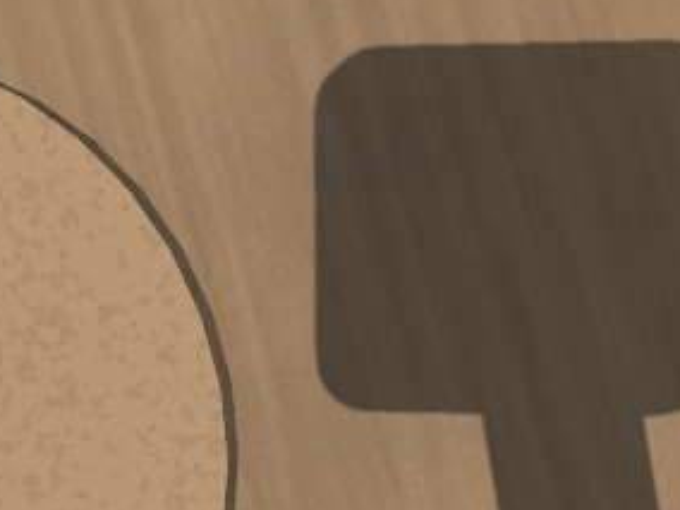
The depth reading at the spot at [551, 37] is 6 in.
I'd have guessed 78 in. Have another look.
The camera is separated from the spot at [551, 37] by 6 in.
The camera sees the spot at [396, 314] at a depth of 6 in.
